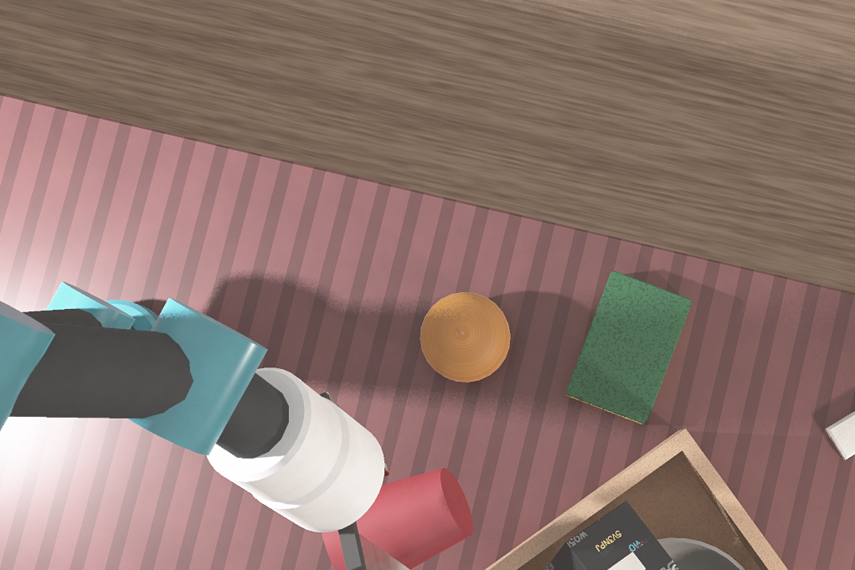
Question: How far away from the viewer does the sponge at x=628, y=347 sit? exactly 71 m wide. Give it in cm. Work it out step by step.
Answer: 71 m can't be right, so I'll go by the picture.
Physical span ≈ 7.1 cm
Opposite edges: (588, 332), (668, 362)
Span in the image = sqrt((668 - 588)^2 + (362 - 332)^2) = 85 px
Focal length ≈ 1420 px
Distance = focal length * physical span / span in the image = 1420 * 7.1 / 85 = 118.6 cm
